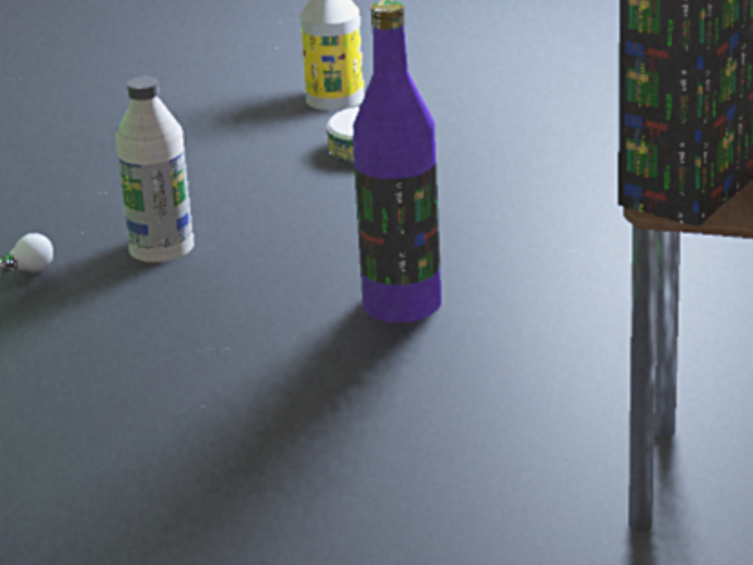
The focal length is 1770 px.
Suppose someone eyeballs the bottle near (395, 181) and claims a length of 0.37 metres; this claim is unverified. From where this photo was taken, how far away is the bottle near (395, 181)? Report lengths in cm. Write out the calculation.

True span ≈ 30.6 cm
Opposite edges: (388, 0), (401, 320)
Span in pixels = √((401 − 388)² + (320 − 0)²) = 320 px
Depth = focal length × true span / span in pixels = 1770 × 30.6 / 320 = 169.3 cm
